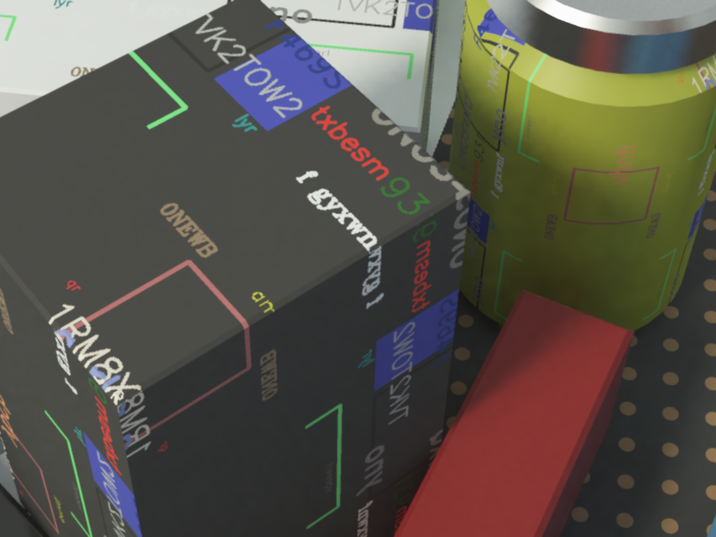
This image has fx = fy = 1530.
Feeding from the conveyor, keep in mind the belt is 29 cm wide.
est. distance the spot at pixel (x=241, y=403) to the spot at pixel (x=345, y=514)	6.9 cm
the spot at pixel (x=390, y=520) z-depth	34.3 cm
